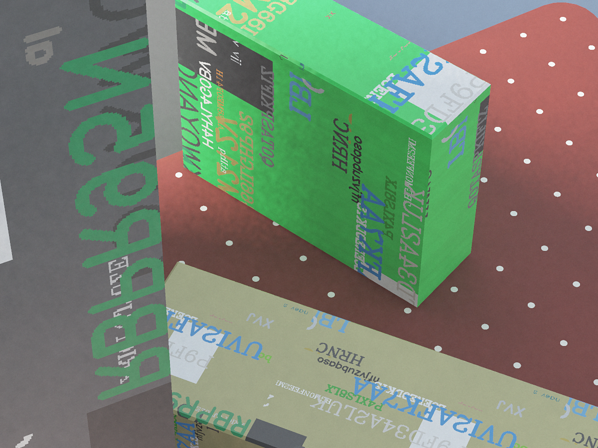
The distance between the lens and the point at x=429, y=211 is 540 millimetres.
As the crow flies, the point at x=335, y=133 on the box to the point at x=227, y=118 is 46 millimetres.
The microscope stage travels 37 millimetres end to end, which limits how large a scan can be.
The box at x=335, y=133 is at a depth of 543 millimetres.
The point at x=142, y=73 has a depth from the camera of 306 millimetres.
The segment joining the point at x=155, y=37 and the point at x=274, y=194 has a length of 98 millimetres.
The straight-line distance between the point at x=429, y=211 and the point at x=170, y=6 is 165 millimetres.
